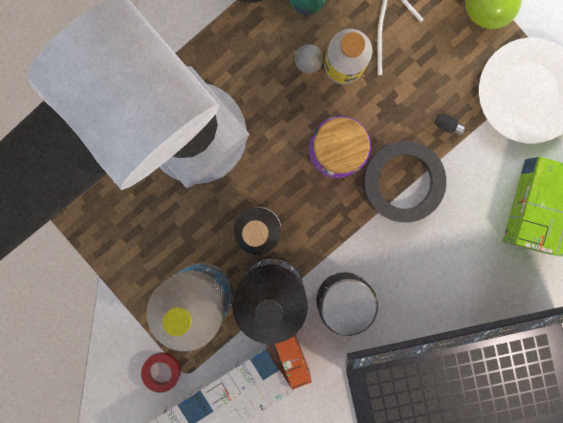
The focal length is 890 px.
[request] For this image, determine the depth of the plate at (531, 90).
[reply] 49.7 inches
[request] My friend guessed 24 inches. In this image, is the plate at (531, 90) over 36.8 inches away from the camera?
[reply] Yes
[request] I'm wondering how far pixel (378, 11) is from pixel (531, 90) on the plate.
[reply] 9.7 inches
